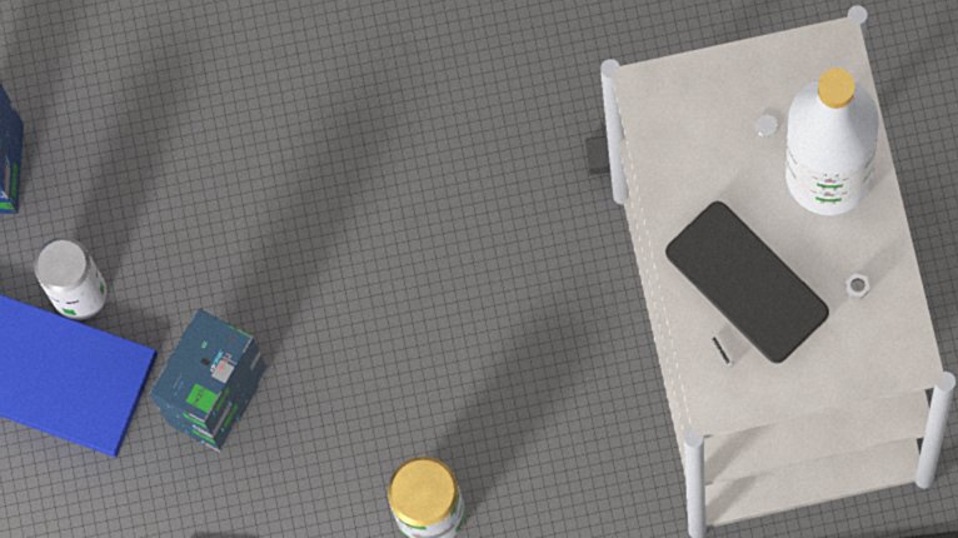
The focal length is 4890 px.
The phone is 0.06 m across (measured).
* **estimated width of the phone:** 0.06 m.
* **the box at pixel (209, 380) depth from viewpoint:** 3.98 m.
